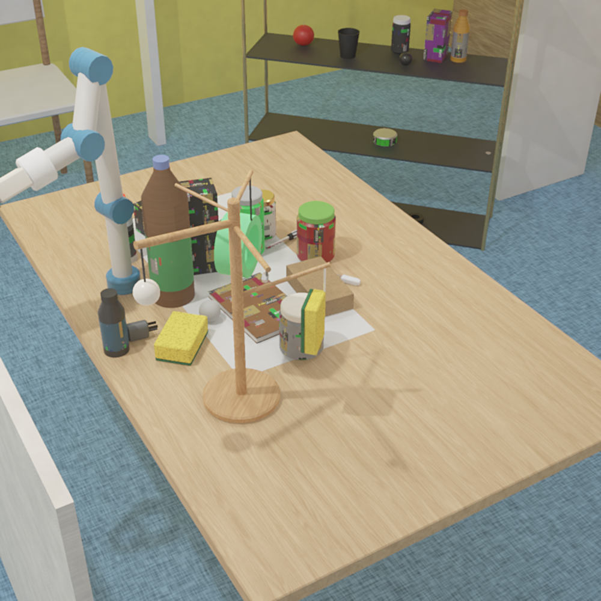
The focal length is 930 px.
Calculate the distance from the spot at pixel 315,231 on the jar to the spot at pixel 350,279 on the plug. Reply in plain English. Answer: approx 0.4 ft
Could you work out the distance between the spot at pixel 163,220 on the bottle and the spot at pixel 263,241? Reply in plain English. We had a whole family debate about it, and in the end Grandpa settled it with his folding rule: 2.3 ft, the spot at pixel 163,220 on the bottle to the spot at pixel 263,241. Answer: According to the information above, 2.3 ft.
